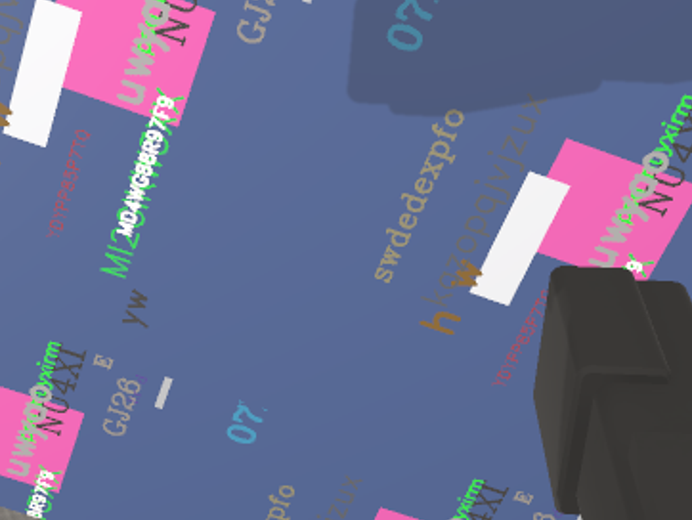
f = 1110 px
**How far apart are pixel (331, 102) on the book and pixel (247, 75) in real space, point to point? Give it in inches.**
0.5

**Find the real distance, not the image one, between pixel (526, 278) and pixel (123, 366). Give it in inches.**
2.8

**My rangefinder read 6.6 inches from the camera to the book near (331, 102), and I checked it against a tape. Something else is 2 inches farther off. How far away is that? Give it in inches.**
8.6

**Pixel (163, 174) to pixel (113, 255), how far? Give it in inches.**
0.7

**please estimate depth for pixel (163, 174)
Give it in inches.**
6.9

